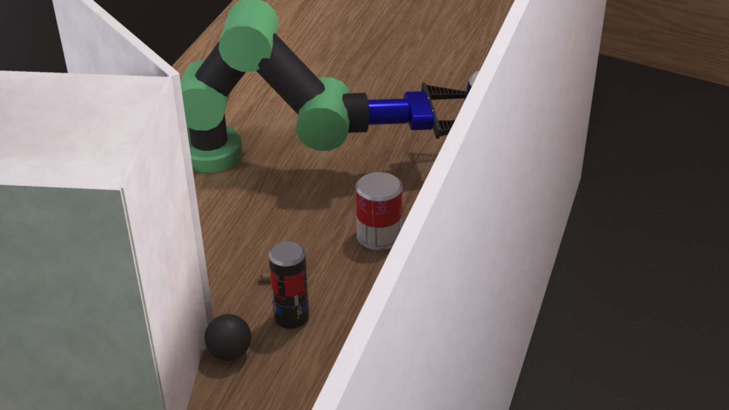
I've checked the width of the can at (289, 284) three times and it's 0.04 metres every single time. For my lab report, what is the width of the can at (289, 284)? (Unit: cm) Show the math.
Actual size ~ 4.0 cm, as given
Answer: 4.0 cm
